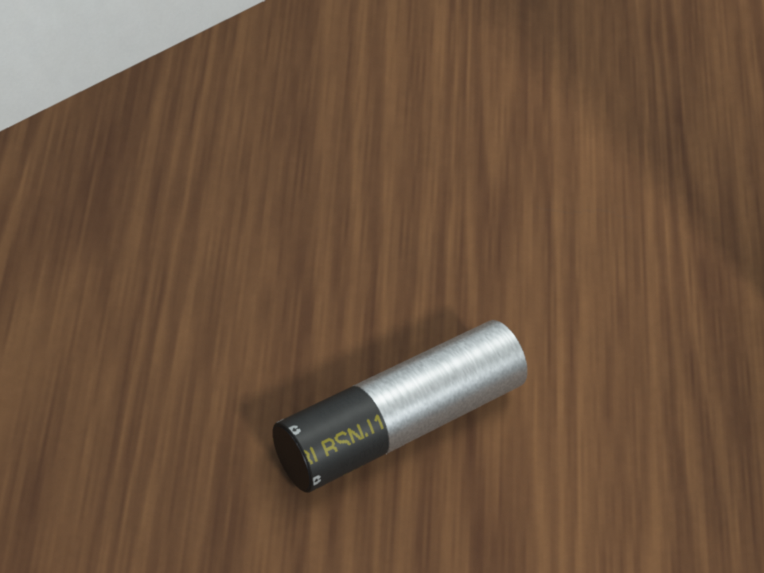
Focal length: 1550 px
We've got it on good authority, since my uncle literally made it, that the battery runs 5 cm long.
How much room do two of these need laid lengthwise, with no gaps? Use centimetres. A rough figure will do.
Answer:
10 cm
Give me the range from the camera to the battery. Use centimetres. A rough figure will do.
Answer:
28 cm
